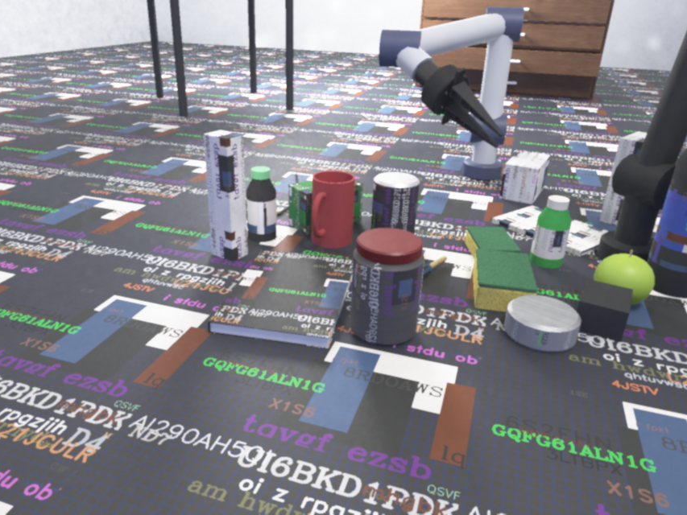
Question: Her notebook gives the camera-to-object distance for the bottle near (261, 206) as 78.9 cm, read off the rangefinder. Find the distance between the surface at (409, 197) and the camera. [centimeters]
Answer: approximately 78 centimeters

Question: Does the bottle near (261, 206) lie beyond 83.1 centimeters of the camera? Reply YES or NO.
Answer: NO

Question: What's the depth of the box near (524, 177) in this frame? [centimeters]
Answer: approximately 99.5 centimeters

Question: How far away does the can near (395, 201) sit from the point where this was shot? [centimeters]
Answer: approximately 77.8 centimeters

